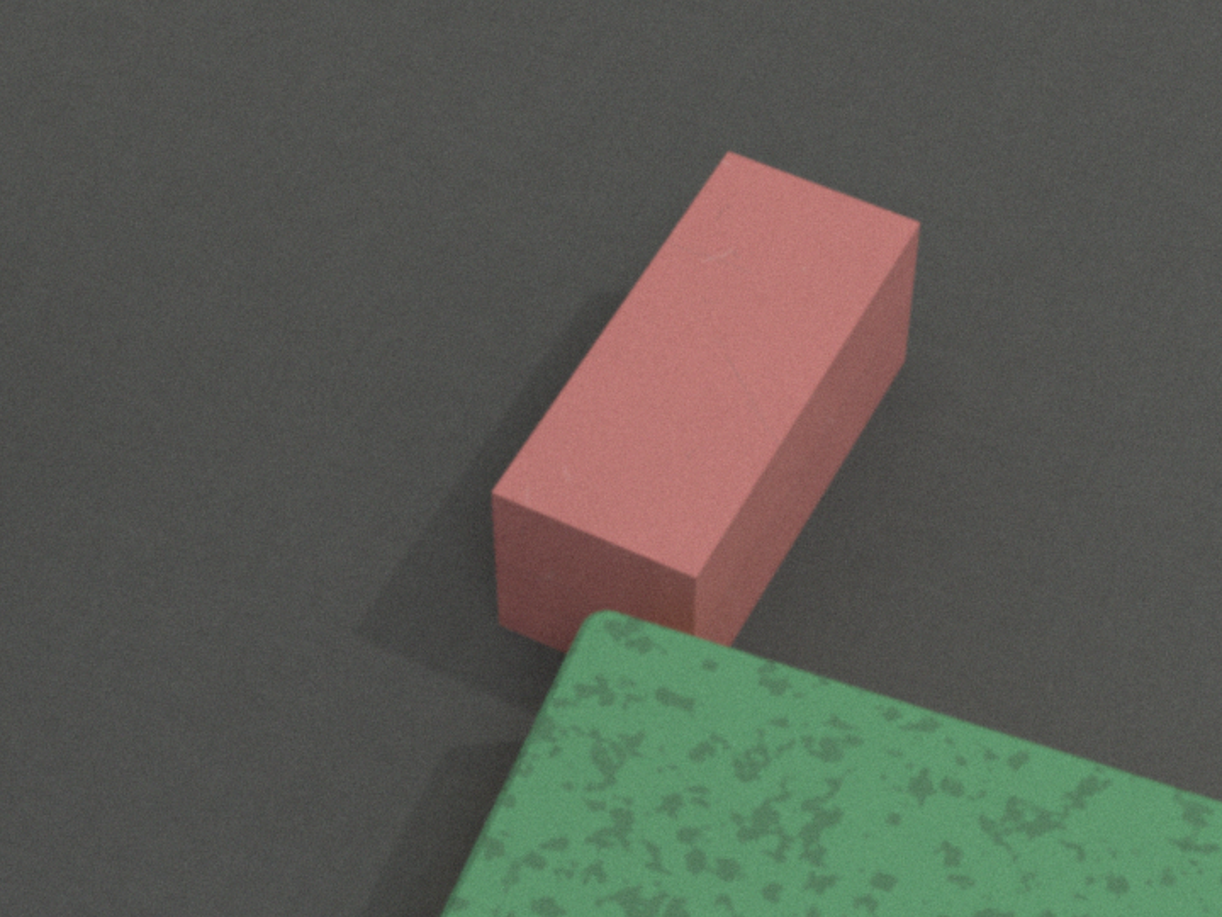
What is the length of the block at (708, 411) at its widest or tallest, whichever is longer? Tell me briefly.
Estimated 72 mm.
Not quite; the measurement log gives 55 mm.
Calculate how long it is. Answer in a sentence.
It's 55 mm, as stated.
